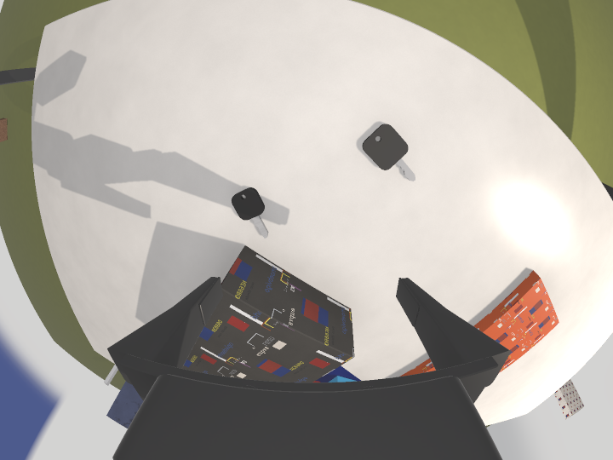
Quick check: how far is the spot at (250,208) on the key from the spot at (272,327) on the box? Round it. ~9 centimetres
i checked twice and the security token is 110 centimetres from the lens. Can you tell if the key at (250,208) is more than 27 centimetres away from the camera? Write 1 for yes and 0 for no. 0
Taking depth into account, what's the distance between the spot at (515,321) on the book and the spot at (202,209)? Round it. roughly 36 centimetres
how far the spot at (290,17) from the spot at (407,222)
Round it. Around 17 centimetres, point to point.
